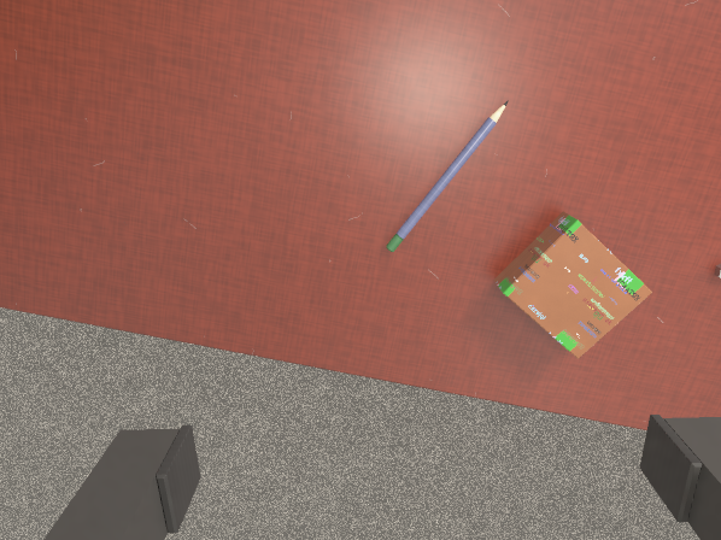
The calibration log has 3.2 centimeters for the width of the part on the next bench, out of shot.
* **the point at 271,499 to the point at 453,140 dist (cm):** 153
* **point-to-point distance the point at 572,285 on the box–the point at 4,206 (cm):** 43.8
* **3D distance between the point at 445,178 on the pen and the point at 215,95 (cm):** 17.8
